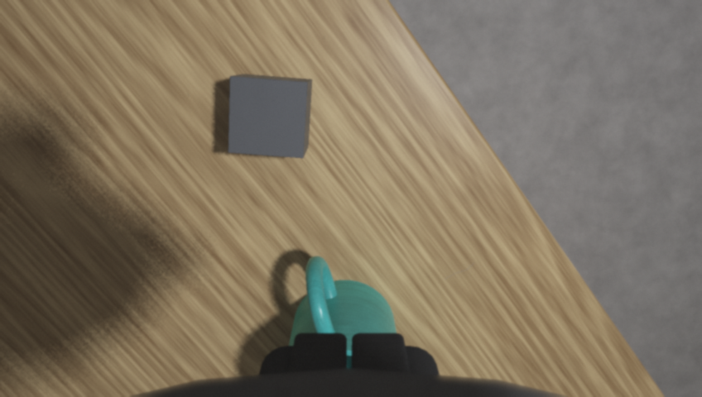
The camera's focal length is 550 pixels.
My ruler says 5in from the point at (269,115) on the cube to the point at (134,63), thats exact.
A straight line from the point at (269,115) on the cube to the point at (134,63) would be 5in long.
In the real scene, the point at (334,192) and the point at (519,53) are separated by 47.8in, point to point.
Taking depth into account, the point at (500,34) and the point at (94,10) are 49.7in apart.
